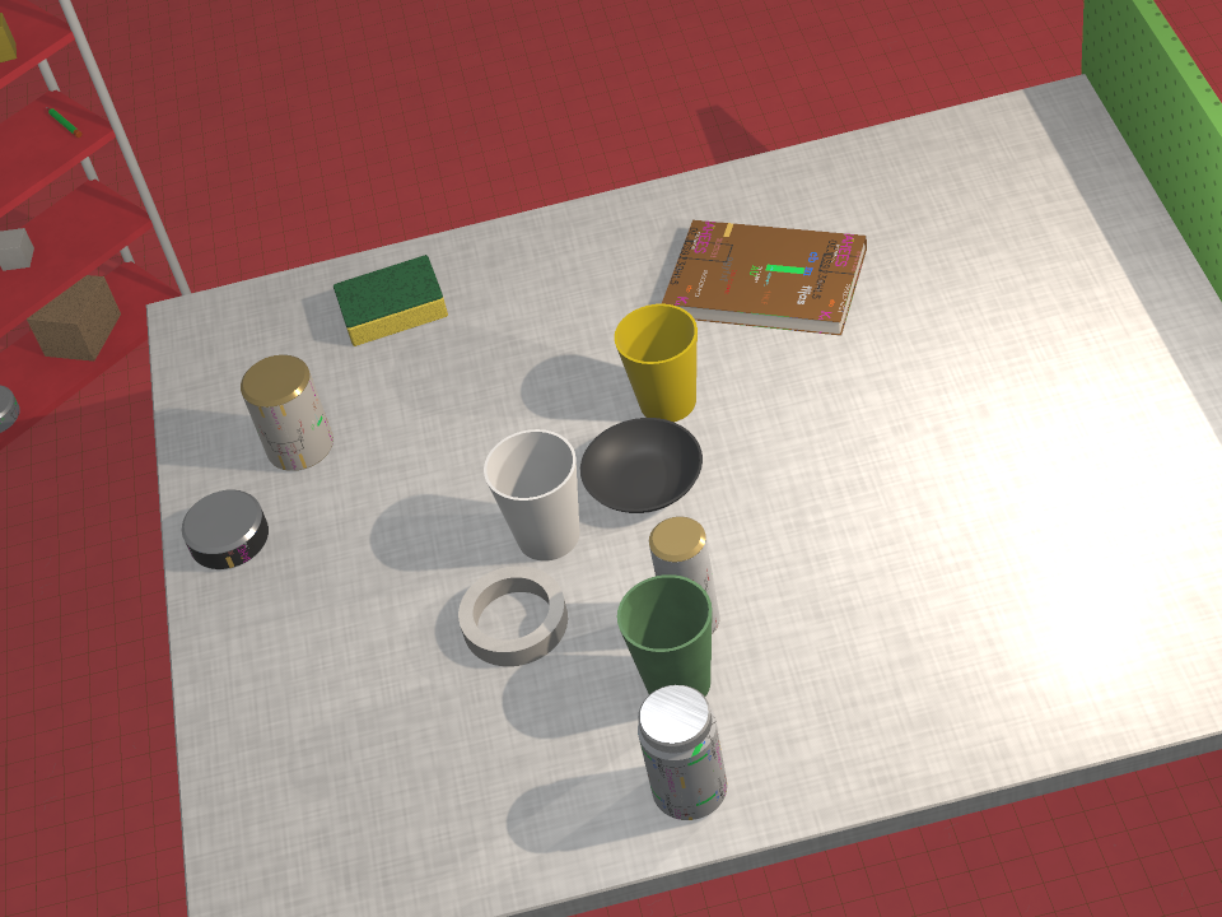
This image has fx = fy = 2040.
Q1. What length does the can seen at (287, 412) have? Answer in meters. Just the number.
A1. 0.12

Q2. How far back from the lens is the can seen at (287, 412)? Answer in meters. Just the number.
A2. 2.11

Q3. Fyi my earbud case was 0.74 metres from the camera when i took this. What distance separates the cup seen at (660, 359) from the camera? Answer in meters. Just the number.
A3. 2.16

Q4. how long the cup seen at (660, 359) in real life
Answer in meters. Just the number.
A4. 0.12

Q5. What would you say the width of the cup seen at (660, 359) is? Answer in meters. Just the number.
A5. 0.07

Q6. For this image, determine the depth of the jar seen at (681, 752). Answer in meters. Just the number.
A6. 1.74

